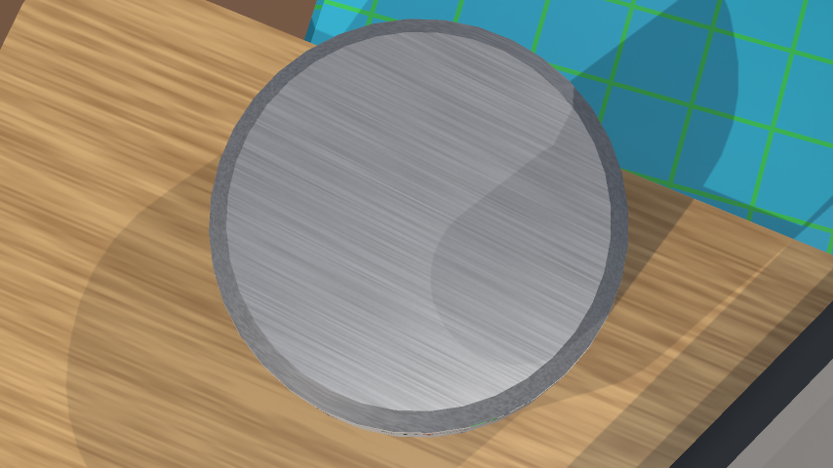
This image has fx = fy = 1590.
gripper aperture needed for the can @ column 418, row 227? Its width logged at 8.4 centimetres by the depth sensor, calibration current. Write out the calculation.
True size ≈ 8.4 cm, as given
No estimate is needed, so the answer is 8.4 cm.
